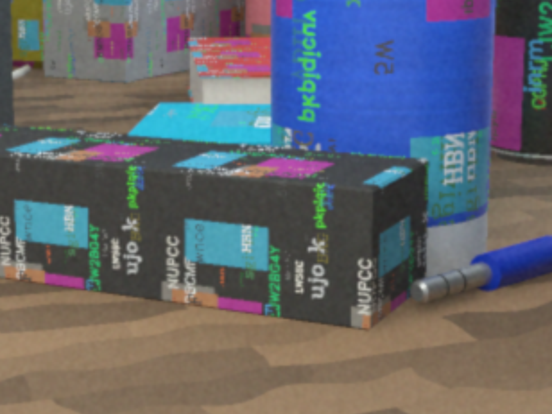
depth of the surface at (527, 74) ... 57.8 cm
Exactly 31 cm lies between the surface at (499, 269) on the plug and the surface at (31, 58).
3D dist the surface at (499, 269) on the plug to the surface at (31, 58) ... 31 cm
